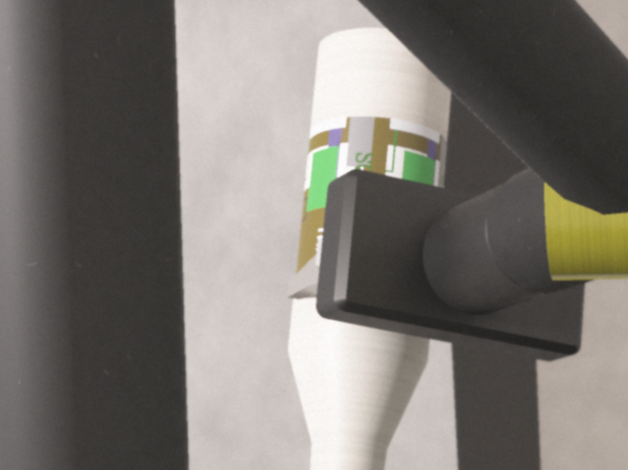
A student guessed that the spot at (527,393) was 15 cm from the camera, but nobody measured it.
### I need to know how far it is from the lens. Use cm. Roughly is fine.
Roughly 311 cm from the viewpoint.

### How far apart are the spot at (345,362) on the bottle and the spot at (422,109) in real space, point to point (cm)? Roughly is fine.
Approximately 12 cm.

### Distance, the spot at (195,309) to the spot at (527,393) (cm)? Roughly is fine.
Somewhere around 176 cm.

